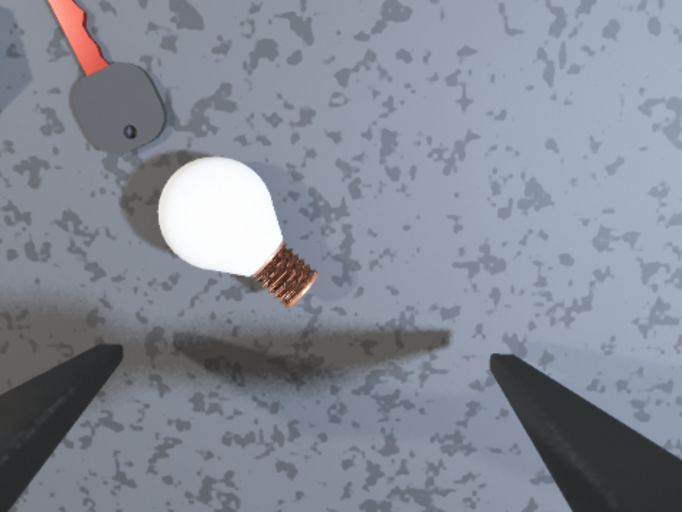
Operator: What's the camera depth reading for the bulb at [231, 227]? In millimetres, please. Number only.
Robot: 148
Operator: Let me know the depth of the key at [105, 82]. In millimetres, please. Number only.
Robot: 164
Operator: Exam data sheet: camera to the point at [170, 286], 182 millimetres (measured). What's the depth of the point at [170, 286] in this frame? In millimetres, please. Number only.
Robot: 182
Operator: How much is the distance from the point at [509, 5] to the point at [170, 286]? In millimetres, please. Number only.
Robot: 127
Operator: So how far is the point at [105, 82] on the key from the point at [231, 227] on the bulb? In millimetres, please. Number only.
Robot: 58
